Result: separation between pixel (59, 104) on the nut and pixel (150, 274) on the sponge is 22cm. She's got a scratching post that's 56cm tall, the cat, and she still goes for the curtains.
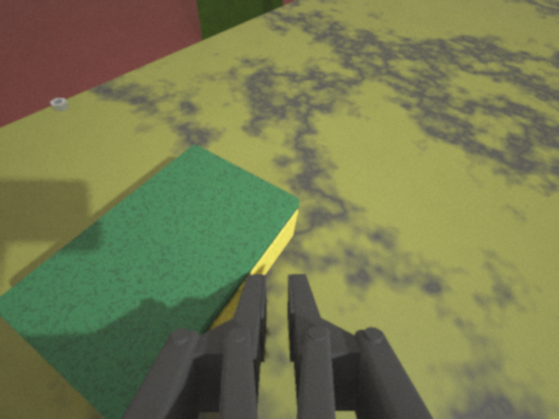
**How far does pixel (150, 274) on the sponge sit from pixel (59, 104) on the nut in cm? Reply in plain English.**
Using the given value, 22cm.

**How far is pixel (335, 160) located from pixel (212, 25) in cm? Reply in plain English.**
253.4cm

